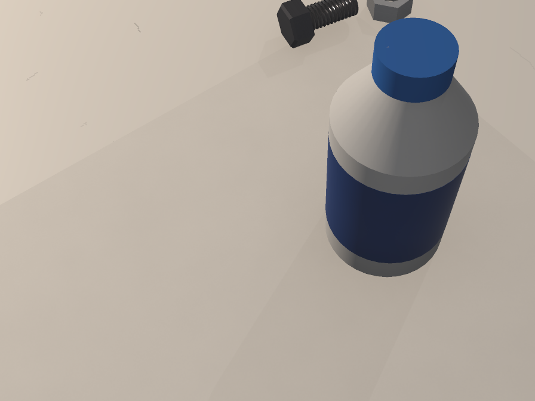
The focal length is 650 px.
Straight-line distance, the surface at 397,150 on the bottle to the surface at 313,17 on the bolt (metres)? Straight line: 0.182 meters.
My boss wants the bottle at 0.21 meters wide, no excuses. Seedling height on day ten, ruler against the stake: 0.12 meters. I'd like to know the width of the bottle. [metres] Around 0.057 meters across.
